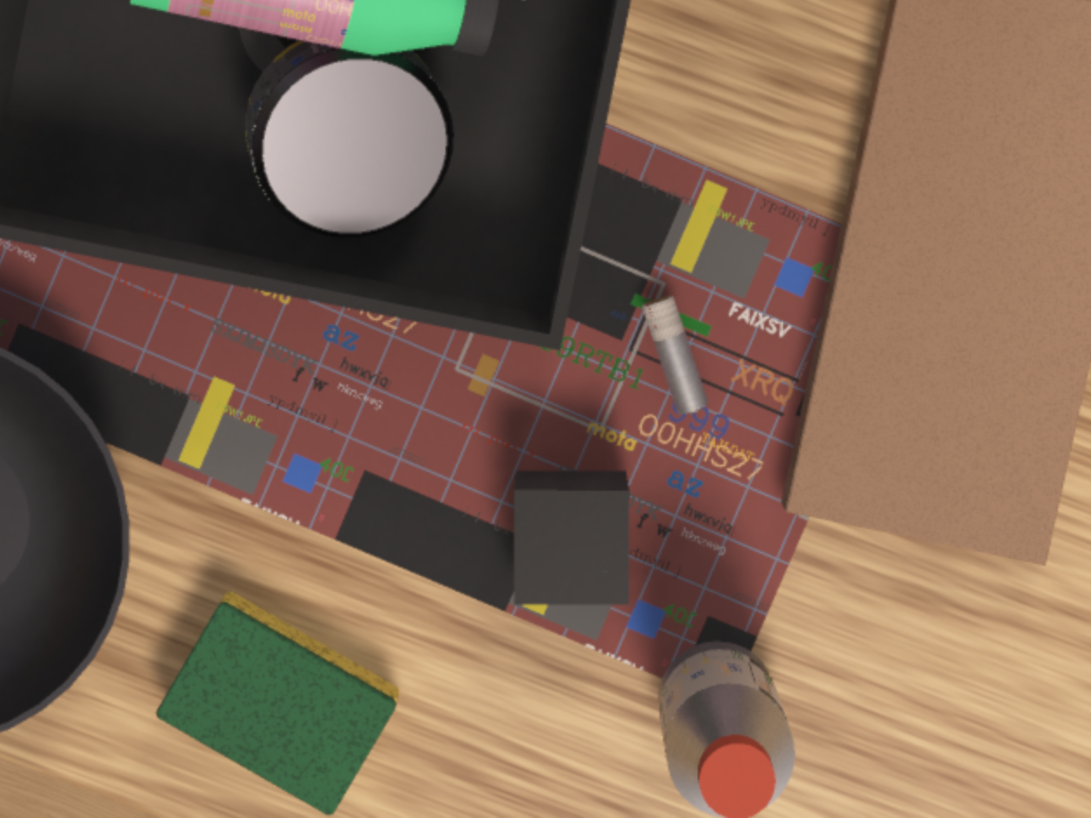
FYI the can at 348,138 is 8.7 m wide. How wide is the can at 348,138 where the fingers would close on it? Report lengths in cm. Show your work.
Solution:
8.7 m can't be right, so I'll go by the picture.
Distance ≈ 103.4 cm
Opposite edges: (246, 131), (452, 151)
Apparent span = √((452 − 246)² + (151 − 131)²) = 207 px
Focal length ≈ 2480 px
Real span = distance × apparent span ÷ focal length = 103.4 × 207 ÷ 2480 = 8.6 cm
